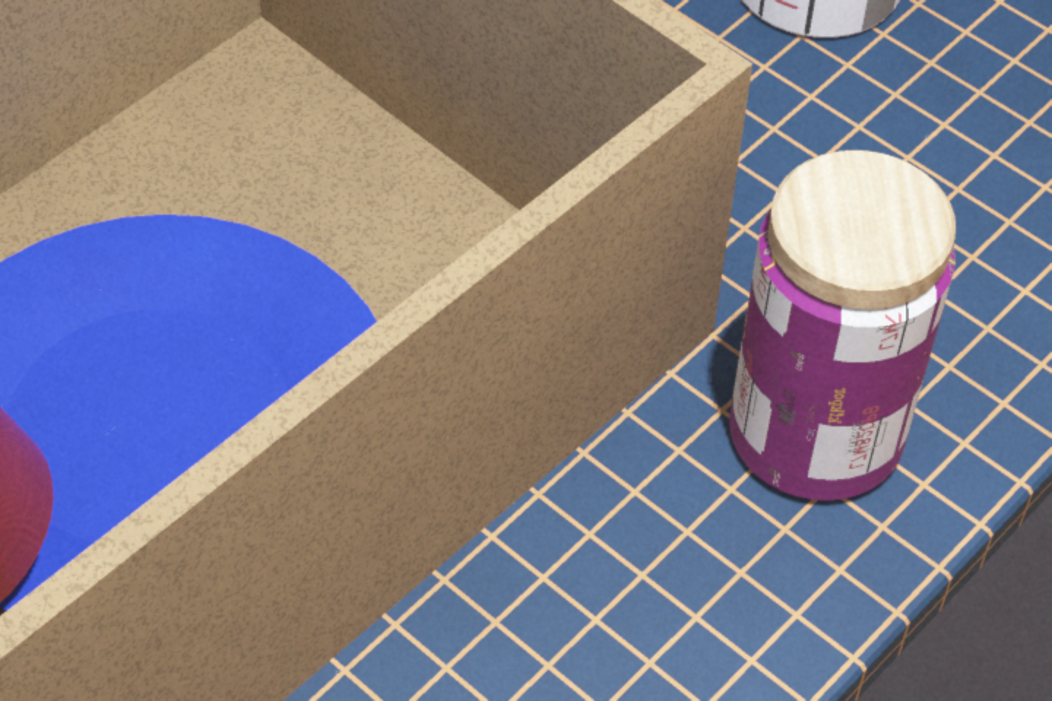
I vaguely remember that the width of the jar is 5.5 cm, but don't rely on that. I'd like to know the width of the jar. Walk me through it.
Distance from the camera ≈ 84.9 cm
Opposite edges: (746, 309), (934, 340)
Apparent span = √((934 - 746)² + (340 - 309)²) = 191 px
Focal length ≈ 2180 px
Actual span = distance from the camera · apparent span / focal length = 84.9 · 191 / 2180 = 7.4 cm
